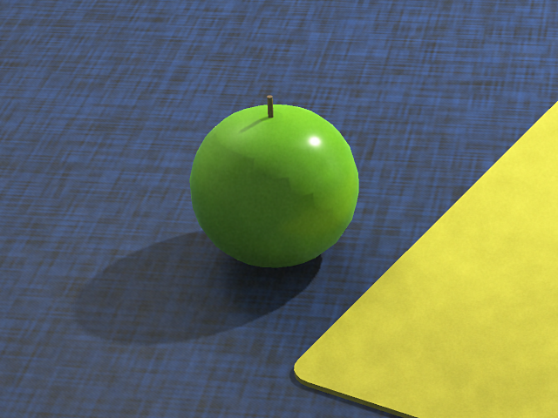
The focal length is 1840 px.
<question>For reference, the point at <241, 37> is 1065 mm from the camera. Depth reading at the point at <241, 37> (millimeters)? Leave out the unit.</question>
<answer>1065</answer>
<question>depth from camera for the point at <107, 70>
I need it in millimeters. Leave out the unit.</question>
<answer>1035</answer>
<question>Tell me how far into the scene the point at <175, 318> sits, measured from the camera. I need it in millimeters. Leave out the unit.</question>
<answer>816</answer>
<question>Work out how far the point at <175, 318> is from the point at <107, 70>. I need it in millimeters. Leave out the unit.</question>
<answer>258</answer>
